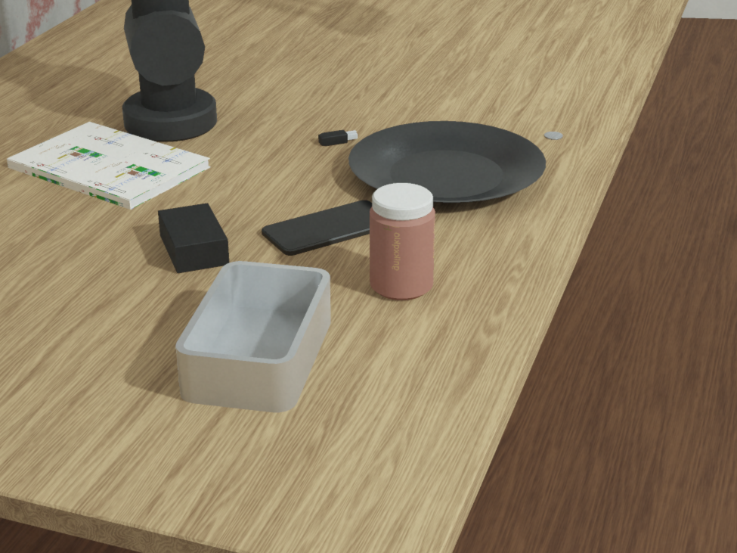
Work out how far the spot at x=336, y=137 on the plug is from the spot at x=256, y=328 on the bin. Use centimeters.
48.6 centimeters
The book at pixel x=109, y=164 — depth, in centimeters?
167.2 centimeters
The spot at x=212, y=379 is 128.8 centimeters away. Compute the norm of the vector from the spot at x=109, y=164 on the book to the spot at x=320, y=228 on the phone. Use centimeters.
35.1 centimeters
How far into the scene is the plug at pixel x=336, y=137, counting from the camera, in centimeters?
186.7 centimeters
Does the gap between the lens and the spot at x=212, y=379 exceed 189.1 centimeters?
No
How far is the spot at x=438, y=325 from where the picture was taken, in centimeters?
143.7 centimeters
